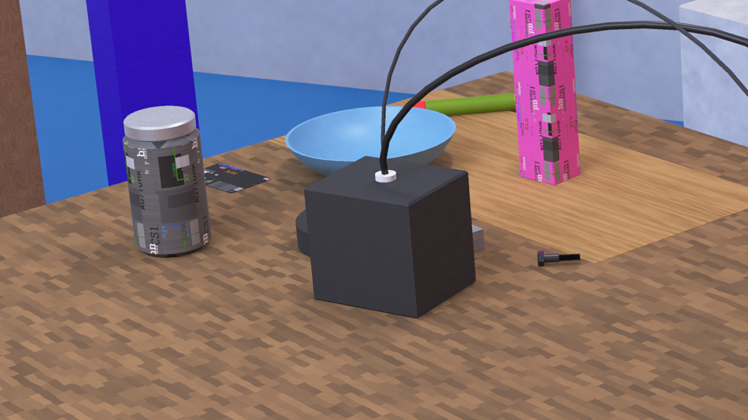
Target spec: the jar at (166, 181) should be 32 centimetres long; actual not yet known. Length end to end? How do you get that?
Distance from the camera ≈ 247.7 cm
Opposite edges: (158, 107), (174, 256)
Size in pixels = √((174 − 158)² + (256 − 107)²) = 150 px
Focal length ≈ 2590 px
Actual size = distance from the camera × size in pixels / focal length = 247.7 × 150 / 2590 = 14.3 cm
